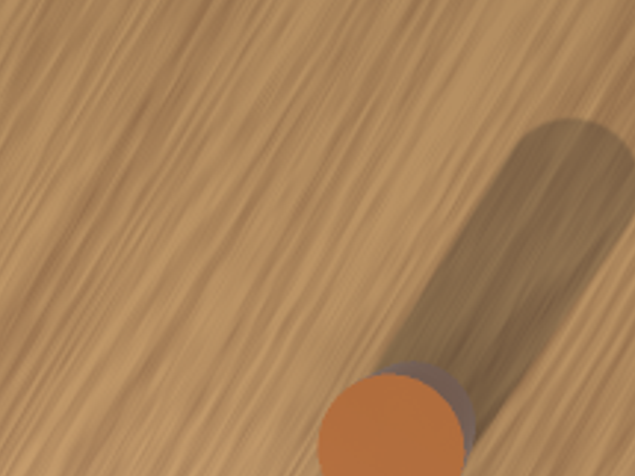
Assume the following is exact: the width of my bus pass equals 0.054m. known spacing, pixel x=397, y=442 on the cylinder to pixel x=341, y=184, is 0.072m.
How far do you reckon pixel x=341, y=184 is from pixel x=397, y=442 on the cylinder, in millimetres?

72 mm

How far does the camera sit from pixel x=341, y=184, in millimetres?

261 mm

